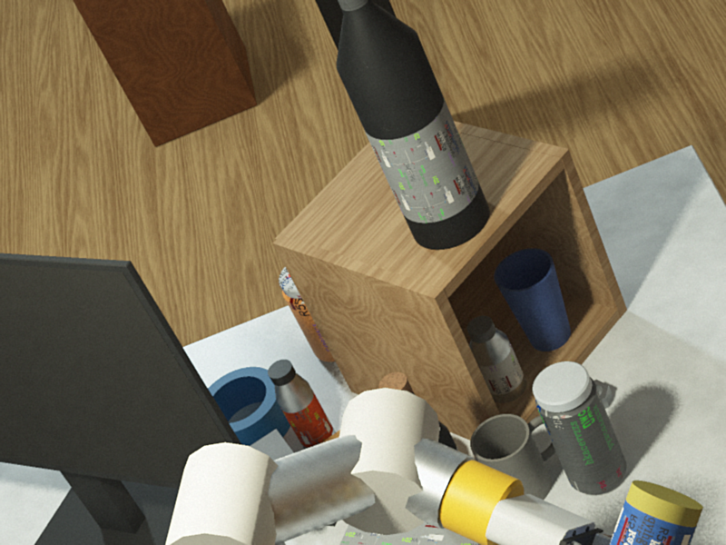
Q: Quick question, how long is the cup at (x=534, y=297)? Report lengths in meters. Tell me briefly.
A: 0.12 m end to end.
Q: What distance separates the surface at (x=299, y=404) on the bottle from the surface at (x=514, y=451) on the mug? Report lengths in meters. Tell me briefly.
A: Just about 0.26 m.
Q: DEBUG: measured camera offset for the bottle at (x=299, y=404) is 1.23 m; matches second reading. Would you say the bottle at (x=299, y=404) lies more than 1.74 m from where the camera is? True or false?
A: false
